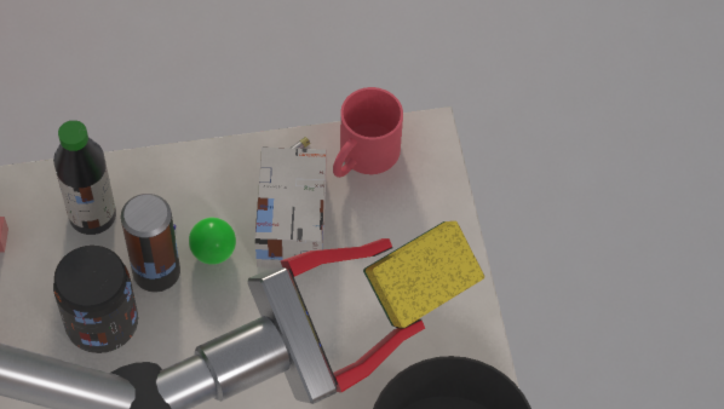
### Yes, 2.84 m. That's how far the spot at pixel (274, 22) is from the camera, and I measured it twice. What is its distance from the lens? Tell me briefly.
No need to estimate: it's 2.84 m.

